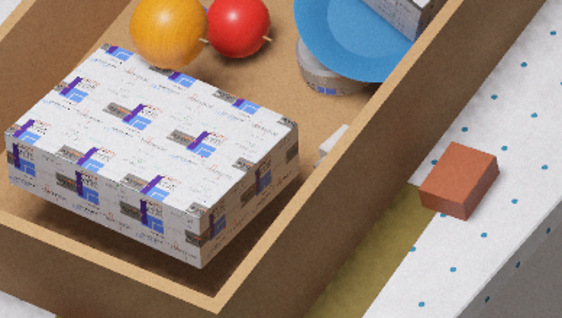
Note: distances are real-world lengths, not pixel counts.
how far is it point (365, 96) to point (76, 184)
approximately 0.32 meters
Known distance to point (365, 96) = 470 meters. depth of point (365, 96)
Roughly 3.39 meters. The 470 meters figure must have the wrong number or unit.
